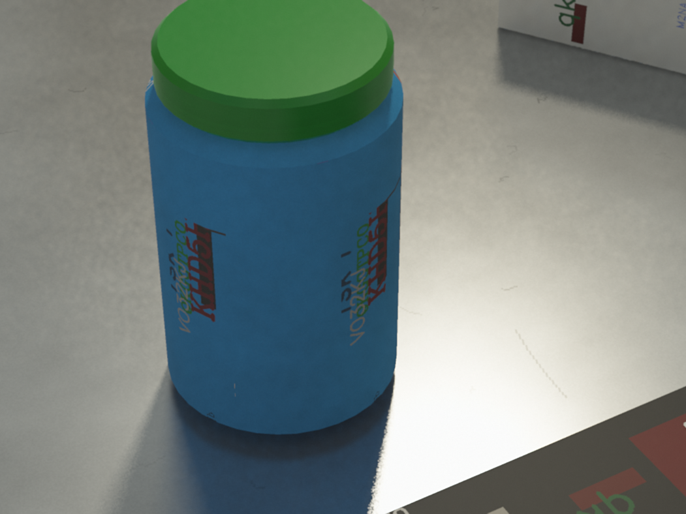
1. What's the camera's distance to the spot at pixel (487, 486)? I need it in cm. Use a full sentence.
The z-distance from the camera to the spot at pixel (487, 486) is 50.8 centimetres.
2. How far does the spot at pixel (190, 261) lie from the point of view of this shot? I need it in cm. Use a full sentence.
The camera sees the spot at pixel (190, 261) at a depth of 51.6 centimetres.
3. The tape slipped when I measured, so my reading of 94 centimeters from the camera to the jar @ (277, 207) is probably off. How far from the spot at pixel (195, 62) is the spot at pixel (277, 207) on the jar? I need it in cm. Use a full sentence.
Between the spot at pixel (277, 207) on the jar and the spot at pixel (195, 62), the distance is 4.8 centimetres.
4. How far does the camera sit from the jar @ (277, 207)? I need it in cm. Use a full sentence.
The scene depth at the jar @ (277, 207) is 49.1 centimetres.
